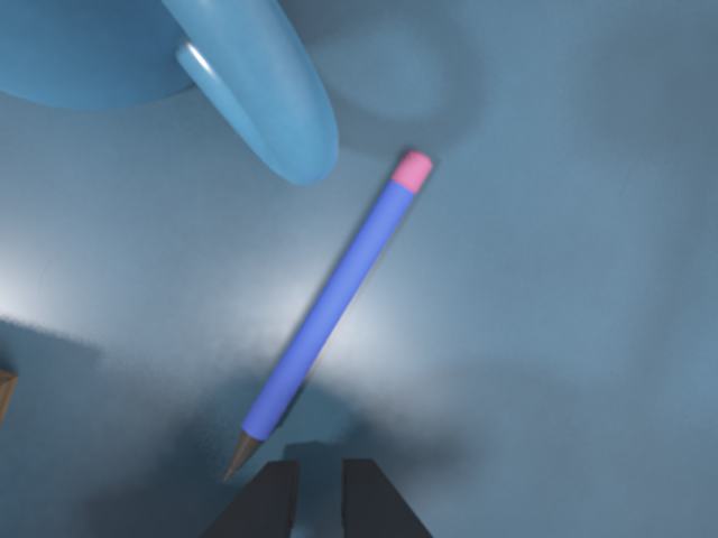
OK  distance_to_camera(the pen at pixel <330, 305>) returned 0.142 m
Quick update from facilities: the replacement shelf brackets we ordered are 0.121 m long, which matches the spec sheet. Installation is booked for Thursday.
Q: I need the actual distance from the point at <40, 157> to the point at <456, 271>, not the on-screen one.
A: Straight line: 0.125 m.
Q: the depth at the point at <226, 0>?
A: 0.057 m.
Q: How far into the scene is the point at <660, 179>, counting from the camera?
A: 0.166 m from the camera.
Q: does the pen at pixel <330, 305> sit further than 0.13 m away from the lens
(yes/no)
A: yes
